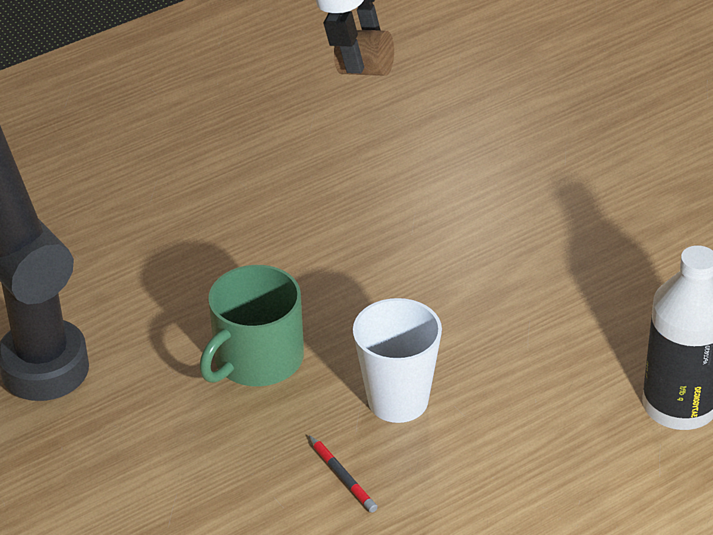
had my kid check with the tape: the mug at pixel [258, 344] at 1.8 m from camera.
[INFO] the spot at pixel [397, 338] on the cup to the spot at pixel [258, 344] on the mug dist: 0.13 m
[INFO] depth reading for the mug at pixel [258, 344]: 1.8 m
